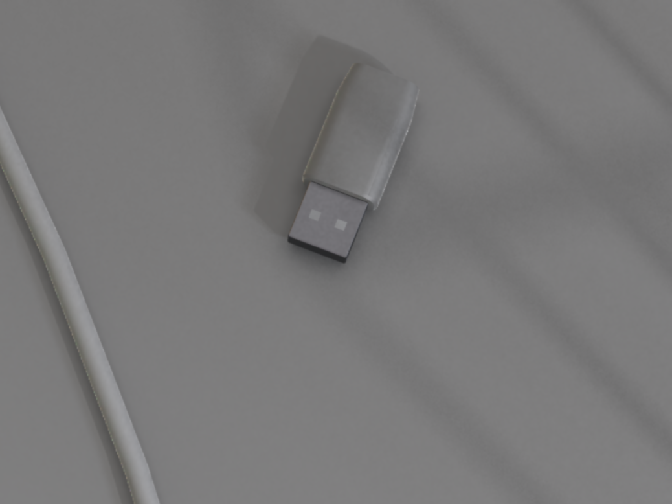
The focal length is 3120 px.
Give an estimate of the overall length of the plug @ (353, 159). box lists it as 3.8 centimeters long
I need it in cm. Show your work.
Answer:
True size ≈ 3.8 cm (your figure)
So the length is 3.8 cm.
